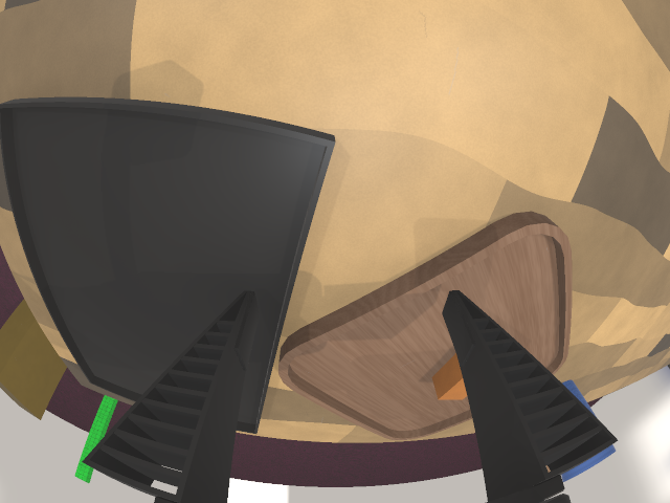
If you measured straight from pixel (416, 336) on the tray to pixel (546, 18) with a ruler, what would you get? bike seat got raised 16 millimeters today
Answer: 173 millimeters
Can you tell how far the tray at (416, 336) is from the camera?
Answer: 155 millimeters
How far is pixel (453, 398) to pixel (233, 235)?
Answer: 175 millimeters
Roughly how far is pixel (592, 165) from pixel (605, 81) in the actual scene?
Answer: 45 millimeters
